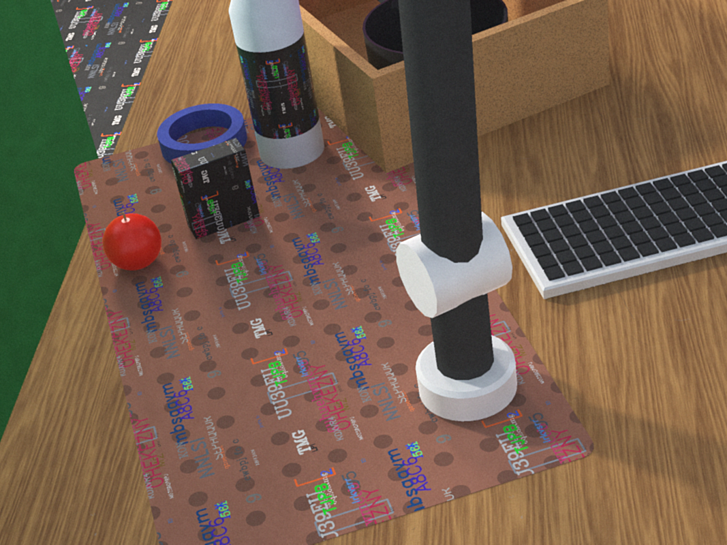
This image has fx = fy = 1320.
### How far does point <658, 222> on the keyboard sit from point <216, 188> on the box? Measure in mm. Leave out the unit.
458

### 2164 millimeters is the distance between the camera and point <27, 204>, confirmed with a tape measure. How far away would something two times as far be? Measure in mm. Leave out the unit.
4328

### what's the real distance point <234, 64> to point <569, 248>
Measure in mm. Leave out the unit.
620

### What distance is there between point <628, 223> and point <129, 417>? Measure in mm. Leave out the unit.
521

